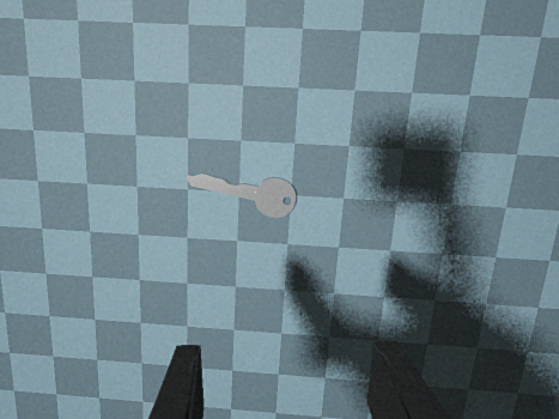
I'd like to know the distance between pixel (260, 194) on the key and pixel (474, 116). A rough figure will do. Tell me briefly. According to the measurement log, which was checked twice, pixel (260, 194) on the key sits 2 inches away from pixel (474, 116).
It's 2 inches, as stated.
